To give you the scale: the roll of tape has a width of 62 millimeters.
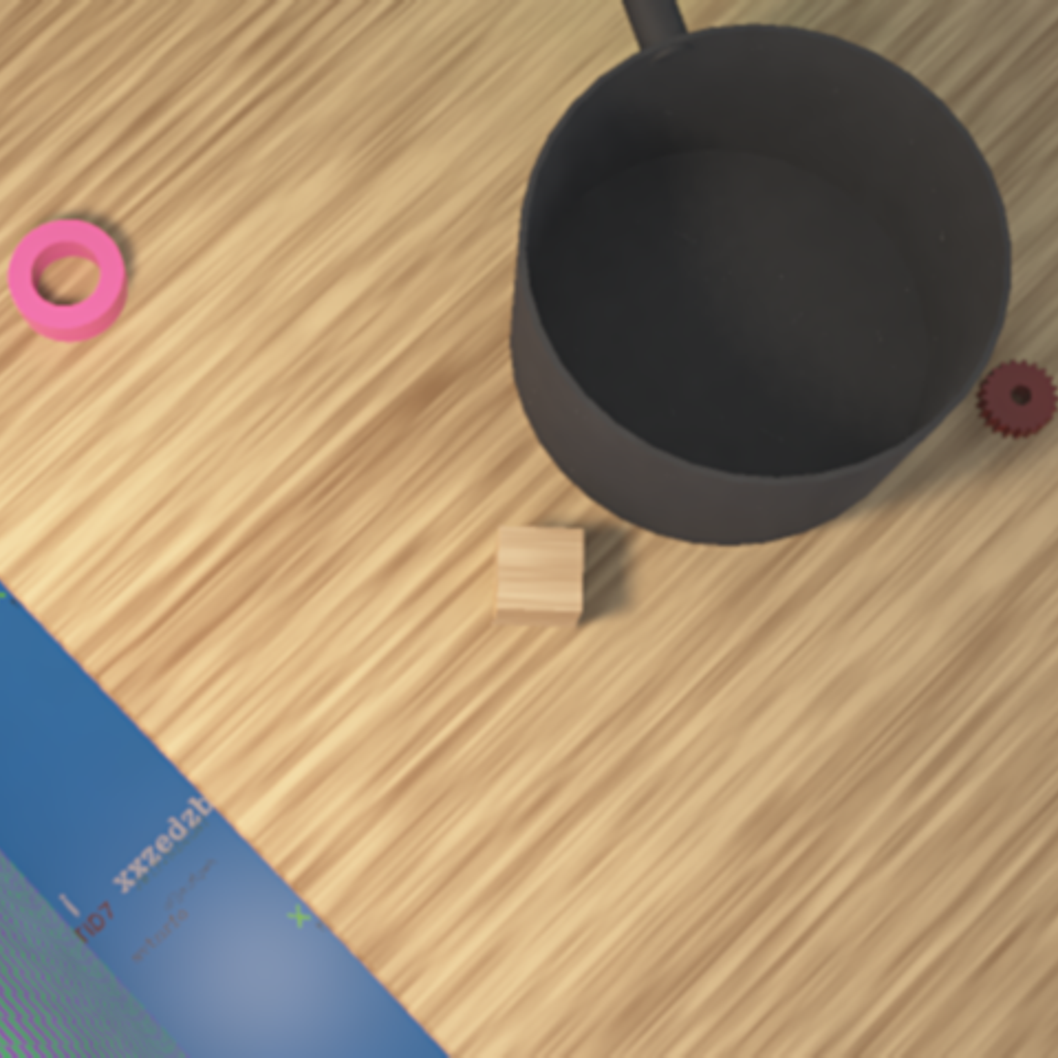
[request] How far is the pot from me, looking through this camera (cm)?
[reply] 108.8 cm from the camera.
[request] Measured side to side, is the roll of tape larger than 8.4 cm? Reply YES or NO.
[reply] NO.
